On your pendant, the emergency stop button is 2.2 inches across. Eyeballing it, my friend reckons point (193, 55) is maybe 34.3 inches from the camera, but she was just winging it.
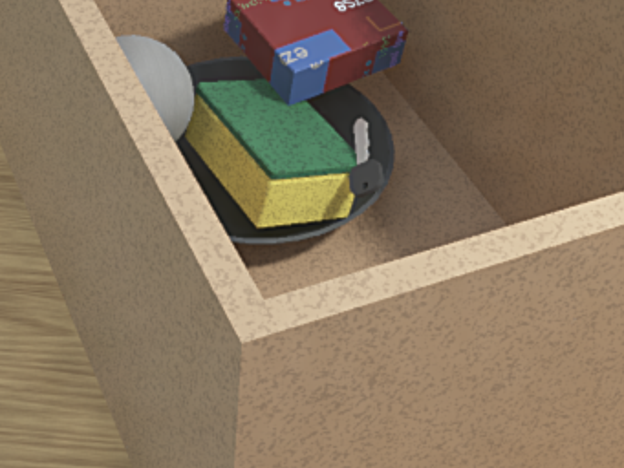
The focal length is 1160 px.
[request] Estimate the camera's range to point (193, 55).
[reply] 28.8 inches
